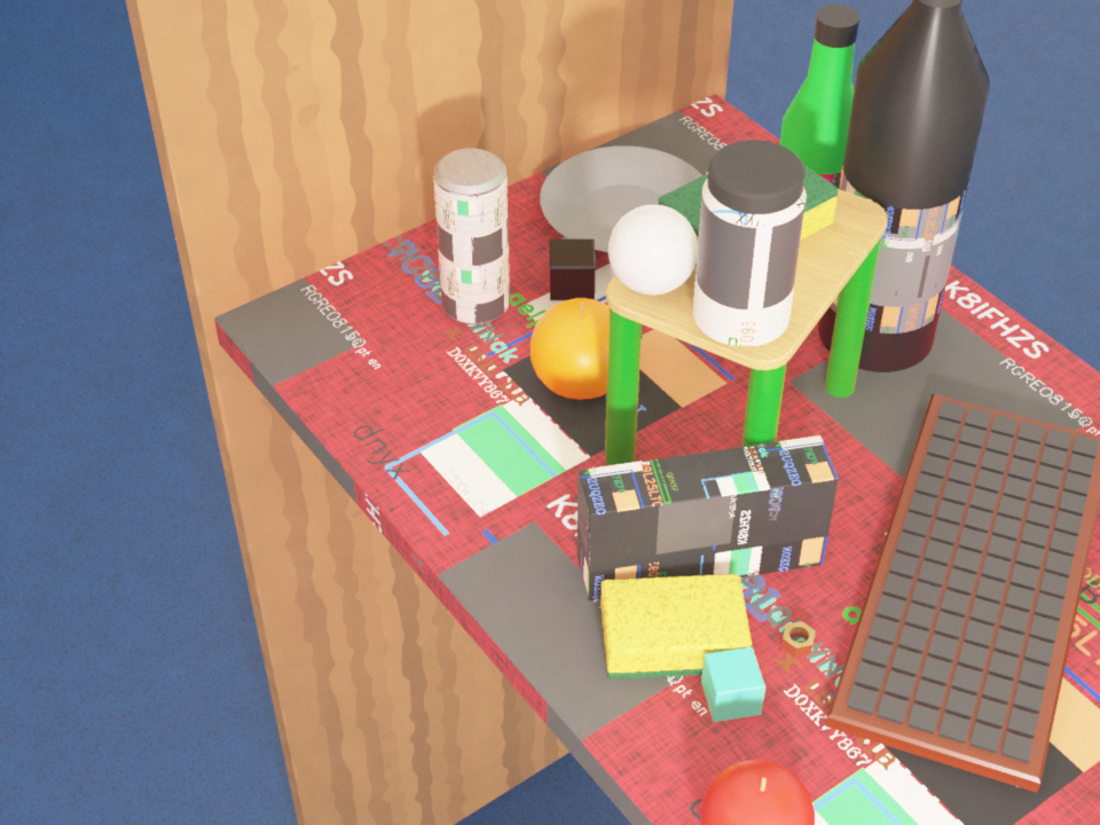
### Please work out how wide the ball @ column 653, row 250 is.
55 mm

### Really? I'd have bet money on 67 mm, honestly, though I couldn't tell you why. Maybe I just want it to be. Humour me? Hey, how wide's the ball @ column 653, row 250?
55 mm

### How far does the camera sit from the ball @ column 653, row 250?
1035 mm

